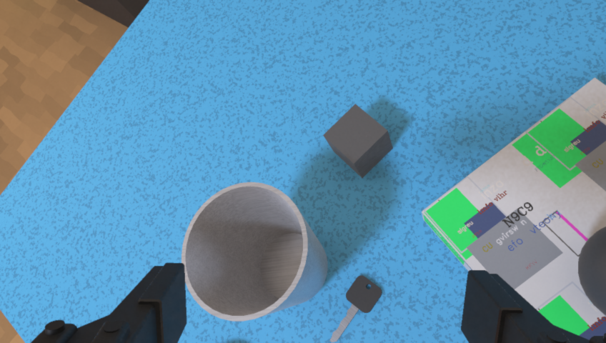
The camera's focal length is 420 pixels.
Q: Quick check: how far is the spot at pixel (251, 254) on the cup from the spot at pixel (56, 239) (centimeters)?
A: 24.1 cm.
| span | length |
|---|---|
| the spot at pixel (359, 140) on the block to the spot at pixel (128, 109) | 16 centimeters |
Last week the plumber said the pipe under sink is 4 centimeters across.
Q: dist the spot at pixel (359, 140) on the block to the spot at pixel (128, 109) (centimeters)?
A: 16 cm.
